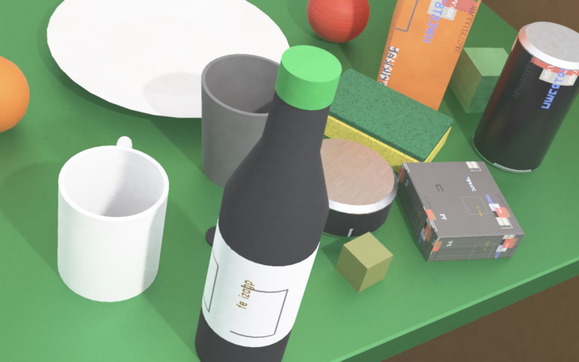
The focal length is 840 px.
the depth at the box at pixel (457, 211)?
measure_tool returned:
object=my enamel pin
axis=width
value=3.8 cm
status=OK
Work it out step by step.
Physical size ≈ 8.2 cm
Opposite edges: (405, 212), (509, 207)
Size in the image = √((509 − 405)² + (212 − 207)²) = 104 px
Depth = focal length × physical size ÷ size in the image = 840 × 8.2 ÷ 104 = 66.2 cm
